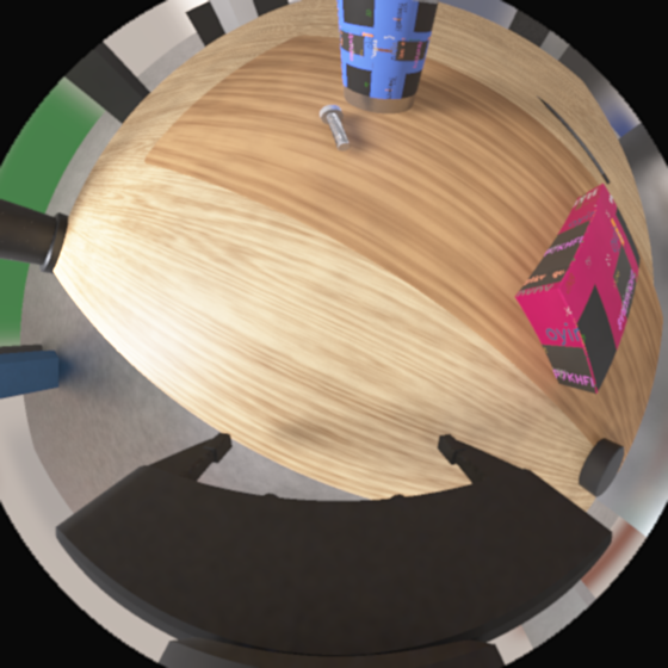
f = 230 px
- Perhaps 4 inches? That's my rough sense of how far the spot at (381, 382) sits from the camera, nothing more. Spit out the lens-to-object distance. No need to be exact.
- 5 inches.
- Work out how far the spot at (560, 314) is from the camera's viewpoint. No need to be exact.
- 3 inches.
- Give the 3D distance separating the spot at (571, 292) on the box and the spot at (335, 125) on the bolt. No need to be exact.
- 6 inches.
